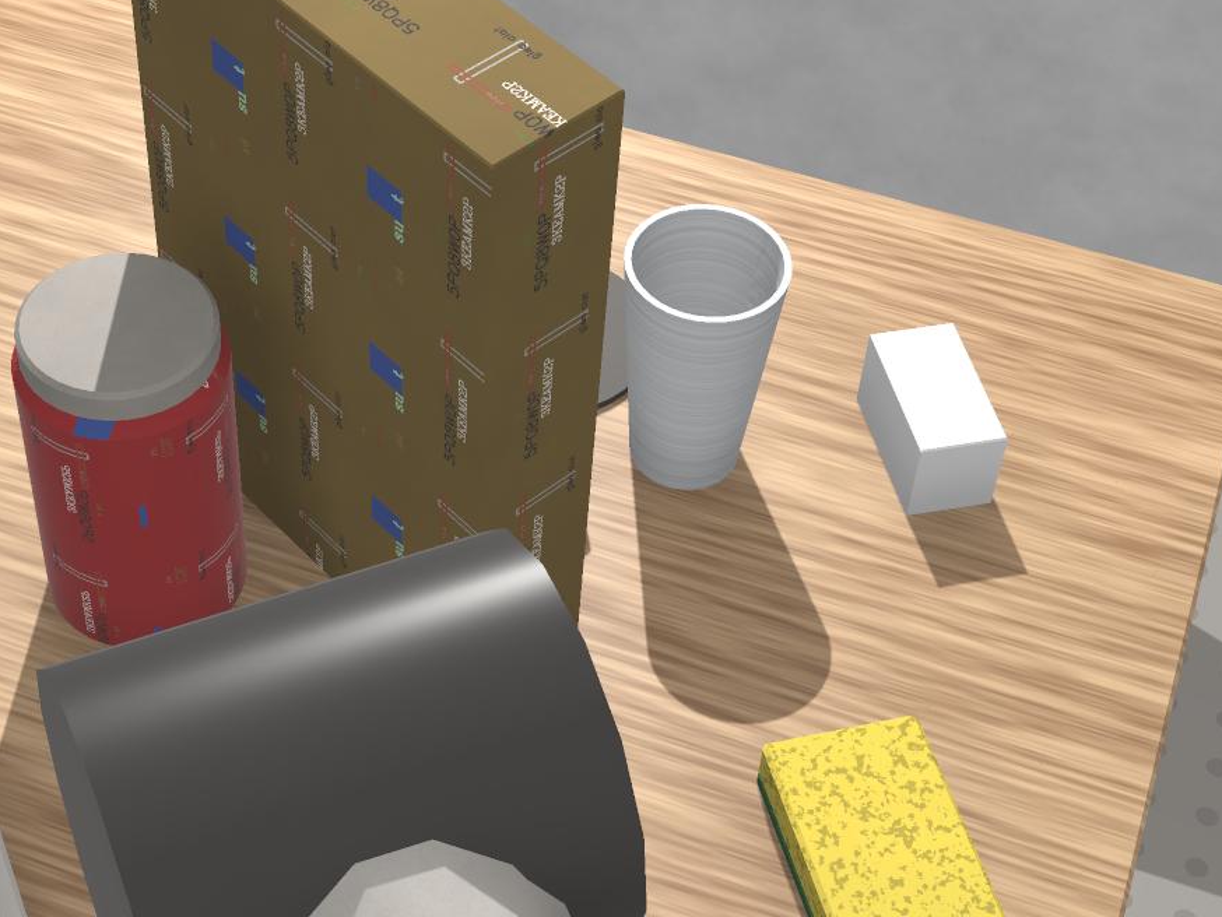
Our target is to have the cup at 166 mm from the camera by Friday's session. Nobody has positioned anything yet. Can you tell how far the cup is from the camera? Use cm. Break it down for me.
Real span ≈ 5.8 cm
Edges: (626, 326), (763, 366)
Apparent span = √((763 - 626)² + (366 - 326)²) = 143 px
Focal length ≈ 2460 px
Distance = focal length · real span / apparent span = 2460 · 5.8 / 143 = 99.8 cm
